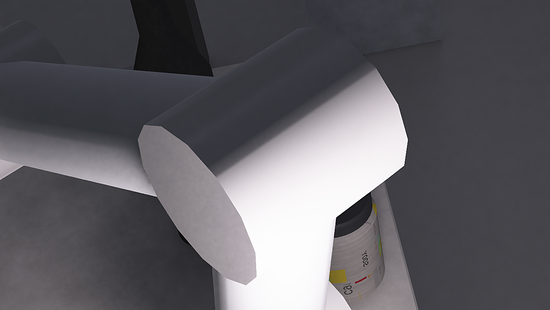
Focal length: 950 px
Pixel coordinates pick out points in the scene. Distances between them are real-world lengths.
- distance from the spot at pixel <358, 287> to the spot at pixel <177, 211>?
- approx. 40.1 cm
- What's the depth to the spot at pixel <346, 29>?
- approx. 270.9 cm
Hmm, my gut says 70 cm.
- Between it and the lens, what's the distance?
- approx. 270.9 cm
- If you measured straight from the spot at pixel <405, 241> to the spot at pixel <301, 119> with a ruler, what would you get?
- approx. 178.8 cm
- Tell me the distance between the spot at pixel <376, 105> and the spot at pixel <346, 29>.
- approx. 228.1 cm
